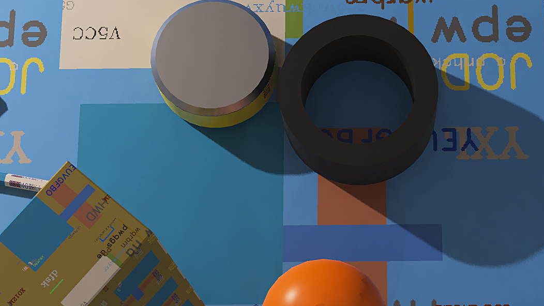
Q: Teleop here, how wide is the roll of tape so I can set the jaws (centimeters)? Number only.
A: 10.4
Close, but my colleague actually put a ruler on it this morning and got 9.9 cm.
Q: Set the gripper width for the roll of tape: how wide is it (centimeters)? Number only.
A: 9.9
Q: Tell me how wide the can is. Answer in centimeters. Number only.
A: 8
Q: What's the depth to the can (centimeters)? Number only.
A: 85.9
